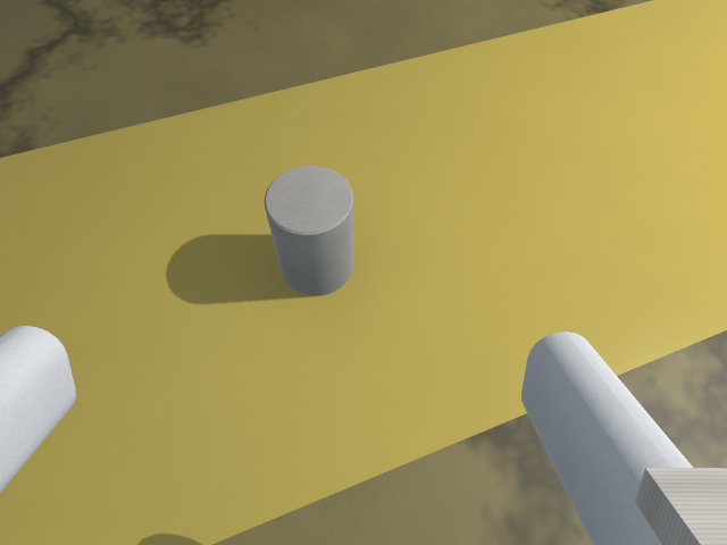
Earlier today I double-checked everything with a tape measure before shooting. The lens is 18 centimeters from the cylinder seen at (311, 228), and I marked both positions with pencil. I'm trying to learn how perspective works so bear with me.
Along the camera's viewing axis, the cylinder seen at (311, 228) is 18 centimeters out.
